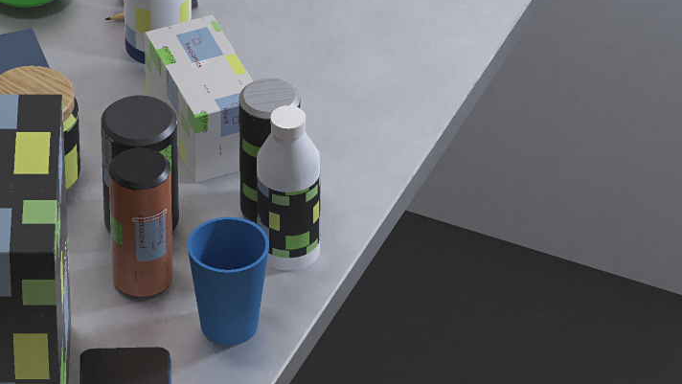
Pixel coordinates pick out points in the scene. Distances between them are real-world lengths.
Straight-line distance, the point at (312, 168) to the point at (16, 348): 0.37 m.
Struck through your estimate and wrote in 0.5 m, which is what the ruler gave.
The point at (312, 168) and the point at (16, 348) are 0.5 m apart.
